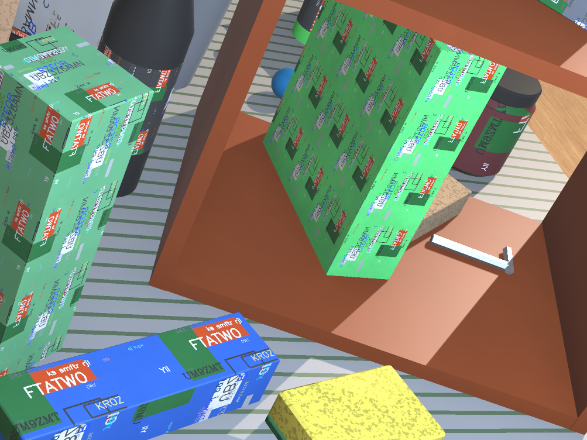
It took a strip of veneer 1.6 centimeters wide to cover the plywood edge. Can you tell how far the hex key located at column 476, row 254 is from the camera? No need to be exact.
98 centimeters
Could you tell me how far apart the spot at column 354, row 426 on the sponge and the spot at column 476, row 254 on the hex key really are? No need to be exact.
28 centimeters
